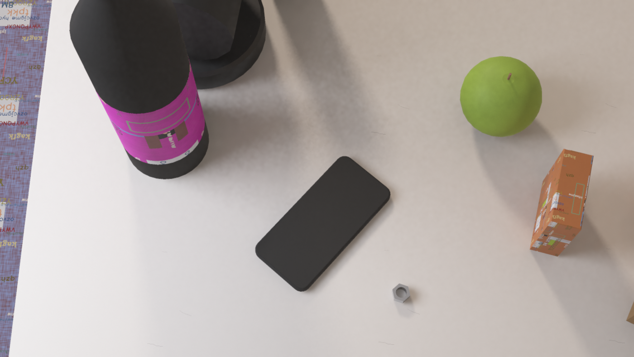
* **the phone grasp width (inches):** 2.7
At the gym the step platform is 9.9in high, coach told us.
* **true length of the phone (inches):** 5.6
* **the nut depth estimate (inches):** 34.3
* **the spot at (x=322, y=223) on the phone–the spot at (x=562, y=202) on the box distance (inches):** 9.3
